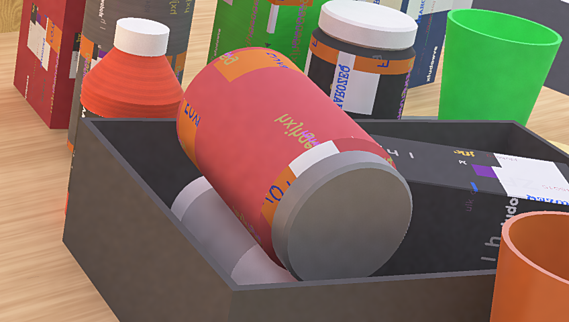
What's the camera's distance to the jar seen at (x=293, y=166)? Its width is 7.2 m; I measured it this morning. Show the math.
7.2 m can't be right, so I'll go by the picture.
Real span ≈ 7.2 cm
Endpoints: (239, 219), (345, 114)
Span in the image = √((345 − 239)² + (219 − 114)²) = 149 px
Focal length ≈ 1330 px
Depth = focal length × real span ÷ span in the image = 1330 × 7.2 ÷ 149 = 64.3 cm
